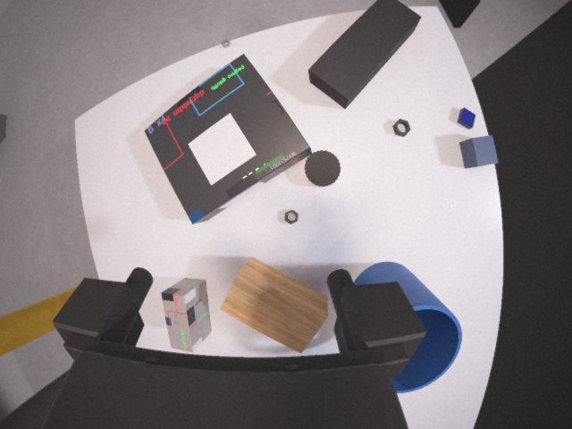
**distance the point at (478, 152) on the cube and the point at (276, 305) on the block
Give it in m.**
0.249 meters

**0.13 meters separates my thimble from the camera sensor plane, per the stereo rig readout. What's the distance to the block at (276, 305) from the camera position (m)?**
0.231 meters

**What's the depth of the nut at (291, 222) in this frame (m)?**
0.264 meters

